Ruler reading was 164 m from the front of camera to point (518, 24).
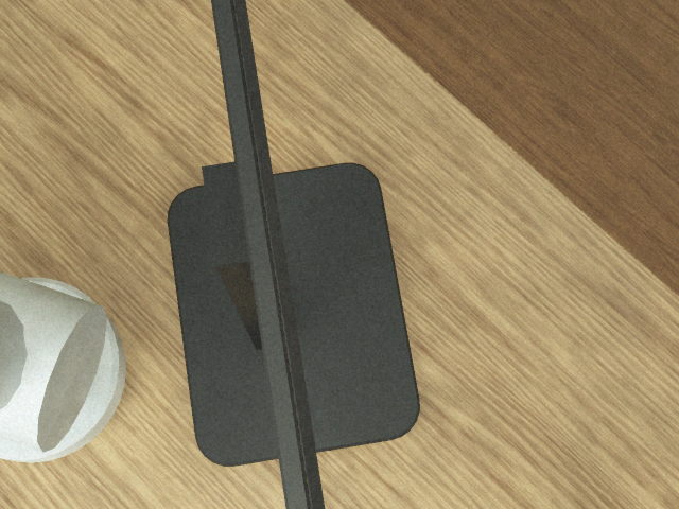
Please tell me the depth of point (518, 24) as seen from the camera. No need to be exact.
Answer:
It looks closer to 164 cm, so I'd double-check that 164 m.
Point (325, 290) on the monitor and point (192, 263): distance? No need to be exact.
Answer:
Just about 10 cm.
